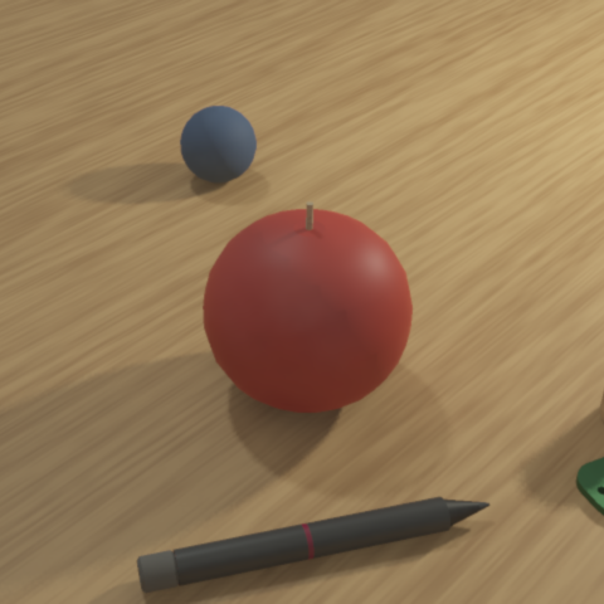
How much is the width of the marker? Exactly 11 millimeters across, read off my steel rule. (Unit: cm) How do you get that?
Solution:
Actual size: about 1.1 cm (your figure)
Answer: 1.1 cm
